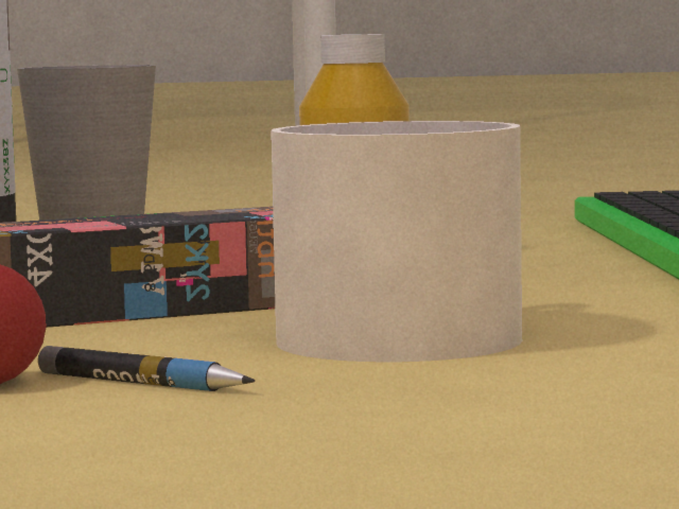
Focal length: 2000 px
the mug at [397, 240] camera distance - 668 millimetres
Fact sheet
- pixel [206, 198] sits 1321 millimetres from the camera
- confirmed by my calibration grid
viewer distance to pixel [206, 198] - 1321 millimetres
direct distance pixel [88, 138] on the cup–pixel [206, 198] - 356 millimetres
